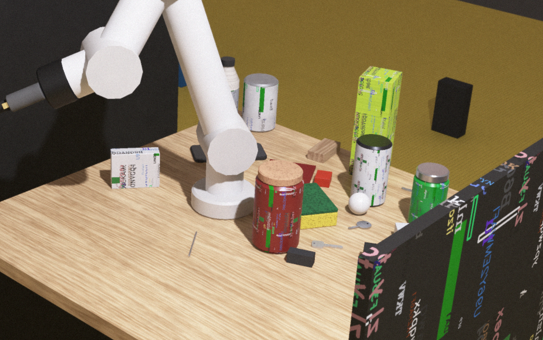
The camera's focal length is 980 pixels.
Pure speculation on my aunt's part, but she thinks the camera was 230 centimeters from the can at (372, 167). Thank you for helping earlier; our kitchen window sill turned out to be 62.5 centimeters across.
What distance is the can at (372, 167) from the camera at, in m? 1.78m
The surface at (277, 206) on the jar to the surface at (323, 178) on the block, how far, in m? 0.29m
